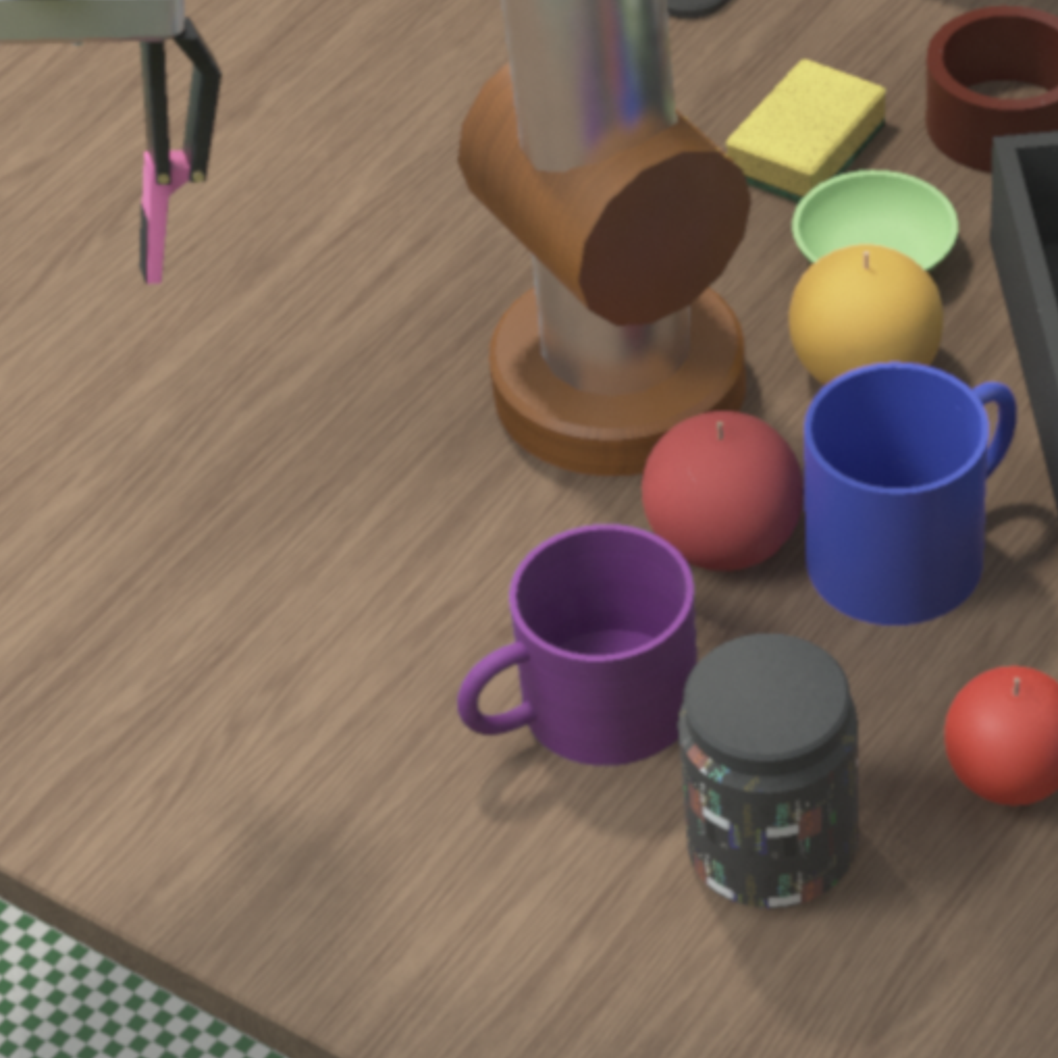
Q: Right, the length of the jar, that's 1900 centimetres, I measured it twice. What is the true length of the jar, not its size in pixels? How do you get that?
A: 1900 centimetres can't be right, so I'll go by the picture.
Depth ≈ 142.6 cm
Edge pixels: (769, 635), (769, 907)
Size in the image = 907 − 635 = 272 px
Focal length ≈ 3180 px
Real size = depth × size in the image / focal length = 142.6 × 272 / 3180 = 12.2 cm
